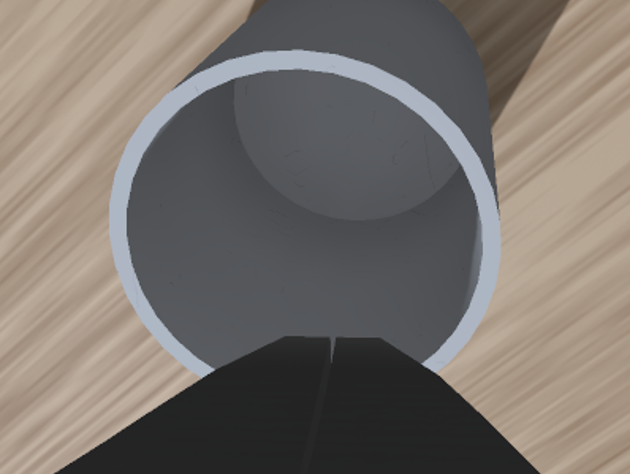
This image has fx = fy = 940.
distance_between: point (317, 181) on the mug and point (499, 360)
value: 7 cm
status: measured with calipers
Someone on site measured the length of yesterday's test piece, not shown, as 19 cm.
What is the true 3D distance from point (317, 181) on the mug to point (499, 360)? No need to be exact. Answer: 7 cm
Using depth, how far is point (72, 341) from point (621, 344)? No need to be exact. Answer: 15 cm
